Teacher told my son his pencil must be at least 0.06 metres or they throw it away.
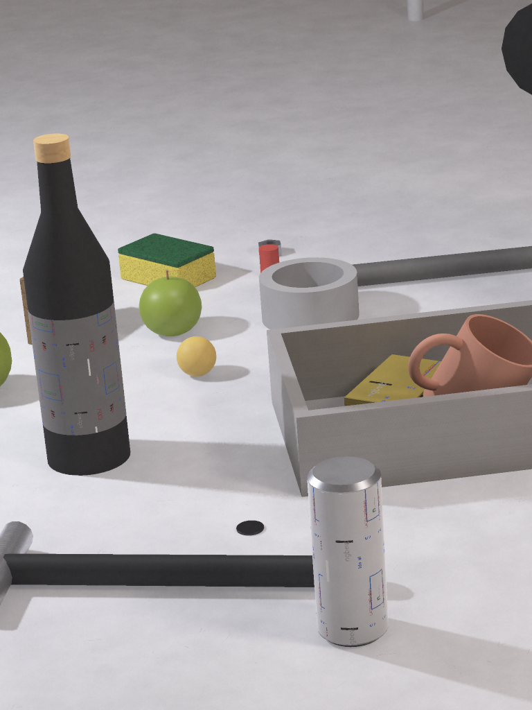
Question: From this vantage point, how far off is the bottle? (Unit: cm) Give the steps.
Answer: Real size ≈ 30.6 cm
Opposite edges: (51, 133), (89, 474)
Size in pixels = √((89 − 51)² + (474 − 133)²) = 343 px
Focal length ≈ 1820 px
Depth = focal length × real size ÷ size in pixels = 1820 × 30.6 ÷ 343 = 162.4 cm
